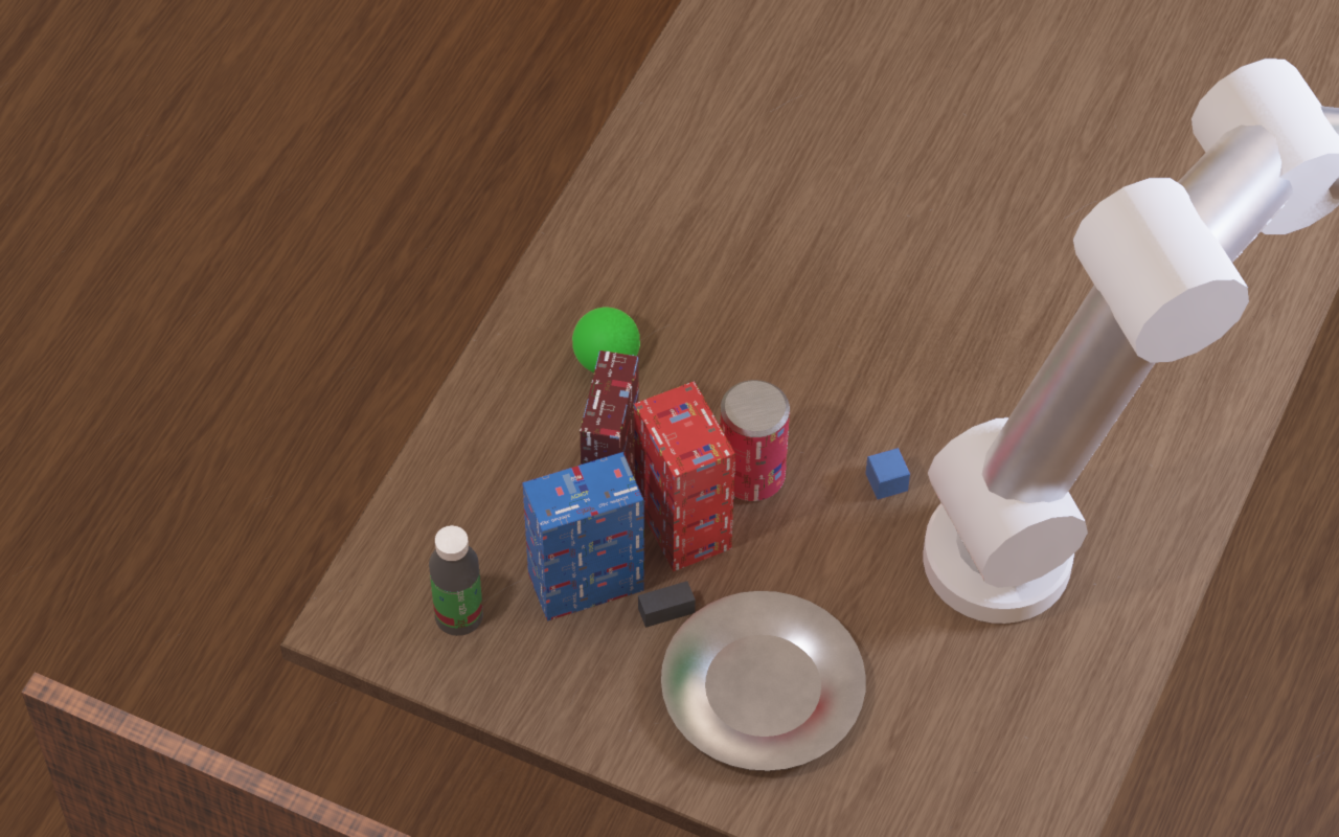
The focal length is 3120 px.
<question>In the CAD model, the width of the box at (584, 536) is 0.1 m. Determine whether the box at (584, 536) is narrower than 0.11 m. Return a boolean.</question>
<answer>True</answer>
